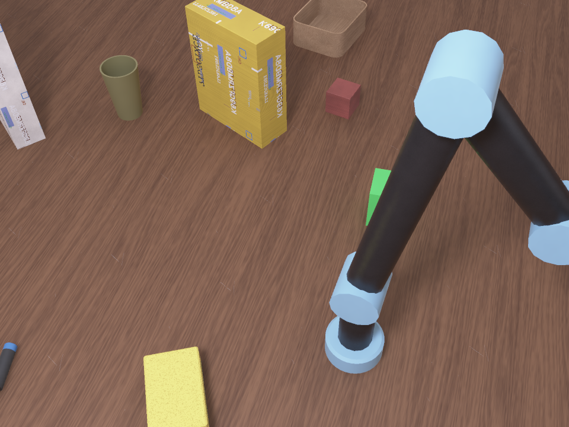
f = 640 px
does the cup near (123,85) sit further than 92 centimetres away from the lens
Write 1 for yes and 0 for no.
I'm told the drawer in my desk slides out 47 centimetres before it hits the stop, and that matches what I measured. 1
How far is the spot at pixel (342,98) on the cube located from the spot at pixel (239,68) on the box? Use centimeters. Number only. 22
